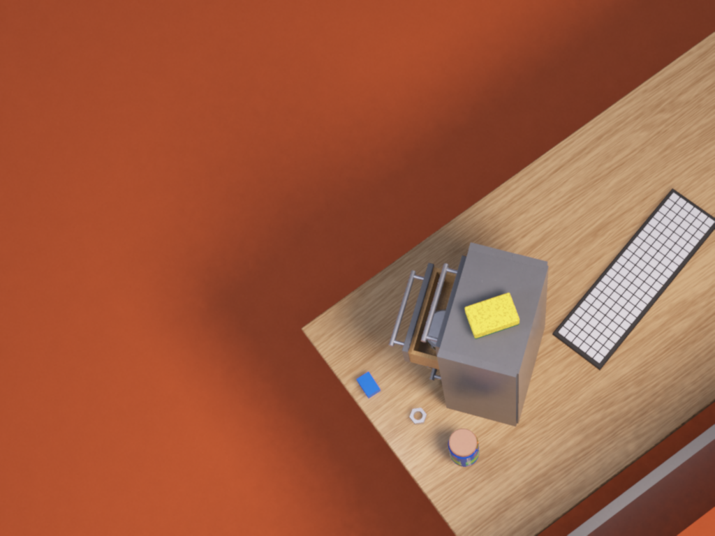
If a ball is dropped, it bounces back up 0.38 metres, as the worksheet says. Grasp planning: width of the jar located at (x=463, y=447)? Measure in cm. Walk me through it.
Depth ≈ 320.0 cm
Endpoints: (449, 449), (478, 446)
Apparent size = √((478 - 449)² + (449 - 446)²) = 29 px
Focal length ≈ 1540 px
True size = depth × apparent size / focal length = 320.0 × 29 / 1540 = 6.0 cm
